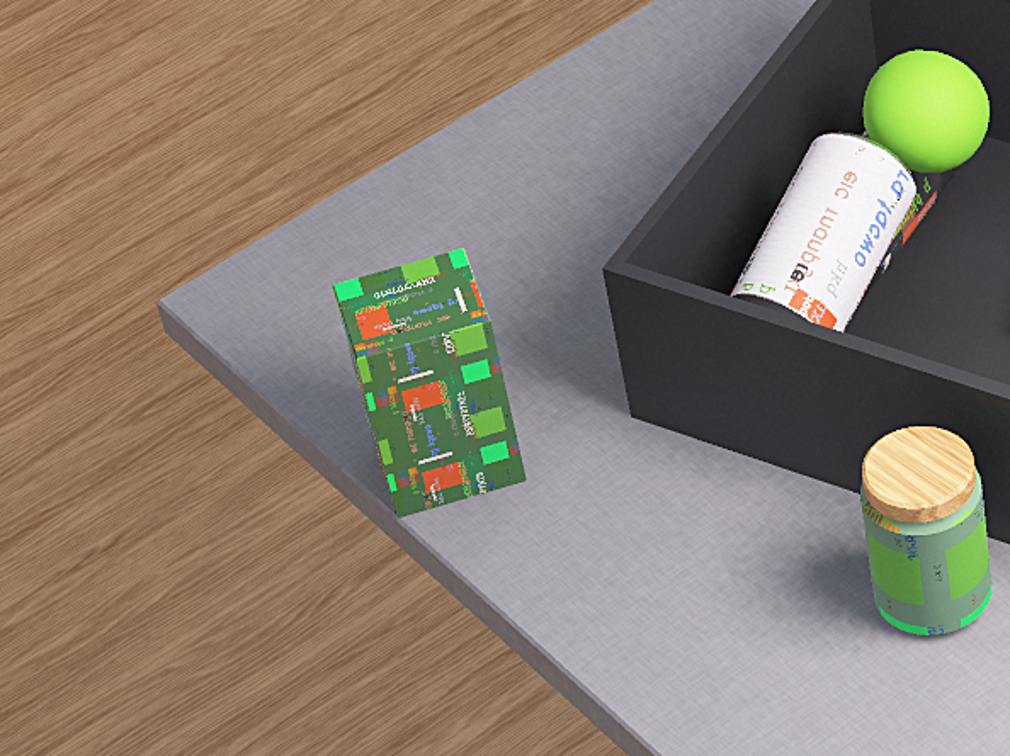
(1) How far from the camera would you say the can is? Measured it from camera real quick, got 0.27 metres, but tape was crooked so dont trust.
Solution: 2.24 metres
